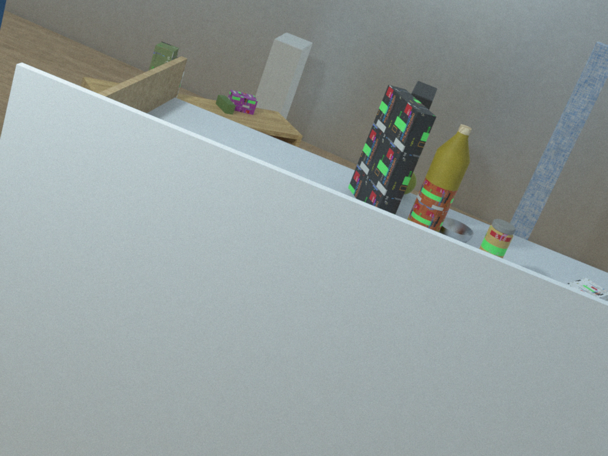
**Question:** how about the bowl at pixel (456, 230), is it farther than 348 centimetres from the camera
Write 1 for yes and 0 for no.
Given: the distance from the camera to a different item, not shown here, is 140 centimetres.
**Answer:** 0.

